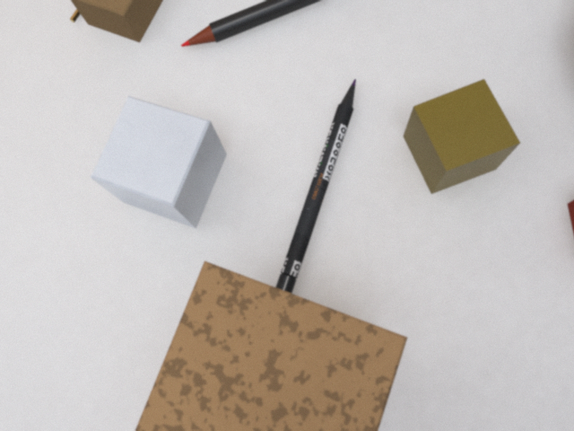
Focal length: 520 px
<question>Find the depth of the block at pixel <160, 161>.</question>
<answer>22.8 cm</answer>
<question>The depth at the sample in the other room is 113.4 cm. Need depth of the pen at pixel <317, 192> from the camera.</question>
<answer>25.5 cm</answer>
